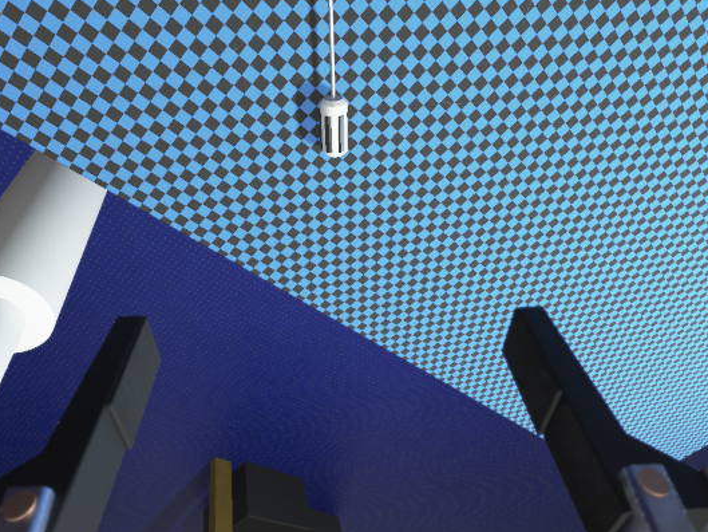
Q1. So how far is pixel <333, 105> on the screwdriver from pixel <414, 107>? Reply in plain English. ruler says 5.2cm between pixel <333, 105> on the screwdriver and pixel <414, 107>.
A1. In the real scene, pixel <333, 105> on the screwdriver and pixel <414, 107> are separated by 5.2cm, point to point.

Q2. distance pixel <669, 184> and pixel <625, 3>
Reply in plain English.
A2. Measured in 3D, the distance from pixel <669, 184> to pixel <625, 3> is 14.5cm.

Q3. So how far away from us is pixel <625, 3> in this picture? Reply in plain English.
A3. Measured from the camera, pixel <625, 3> is 26.1cm away.

